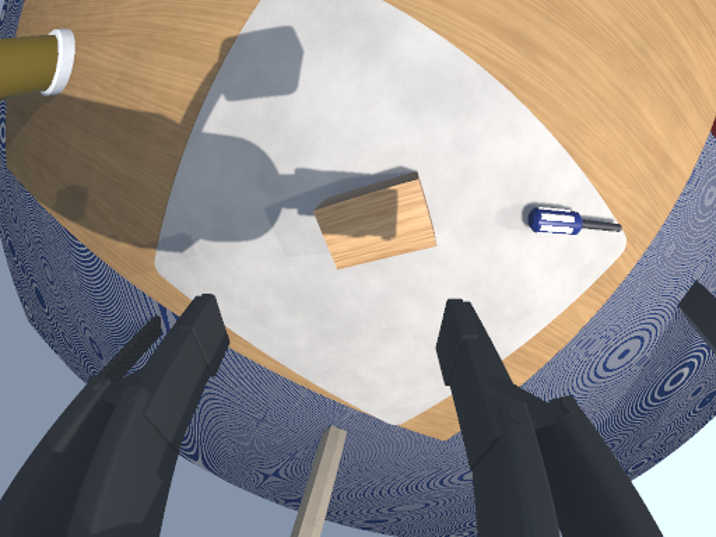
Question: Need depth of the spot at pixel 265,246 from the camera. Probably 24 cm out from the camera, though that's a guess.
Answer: 23.8 cm

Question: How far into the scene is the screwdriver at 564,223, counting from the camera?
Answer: 16.7 cm

